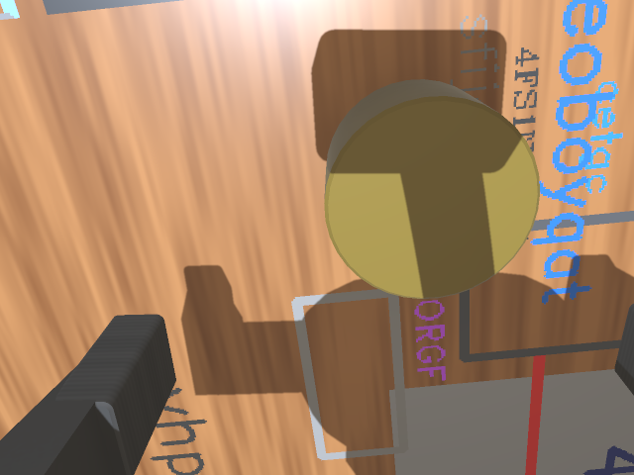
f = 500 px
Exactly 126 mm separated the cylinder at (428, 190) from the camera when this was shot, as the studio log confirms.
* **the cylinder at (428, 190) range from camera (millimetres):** 126
